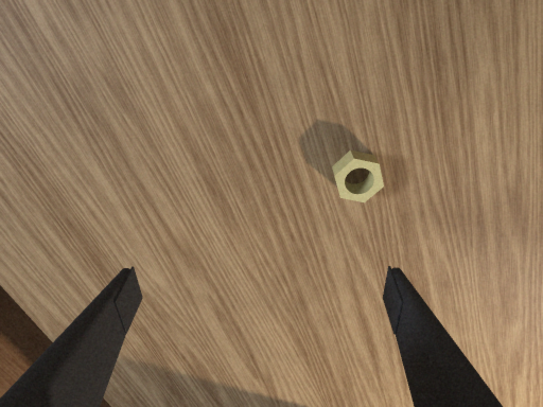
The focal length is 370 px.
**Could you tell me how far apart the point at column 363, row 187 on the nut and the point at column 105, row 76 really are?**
15.9 centimetres

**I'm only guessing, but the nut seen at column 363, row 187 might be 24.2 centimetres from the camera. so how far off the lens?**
22 centimetres

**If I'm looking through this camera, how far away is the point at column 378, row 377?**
31.6 centimetres

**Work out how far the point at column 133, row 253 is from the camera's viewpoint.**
26 centimetres

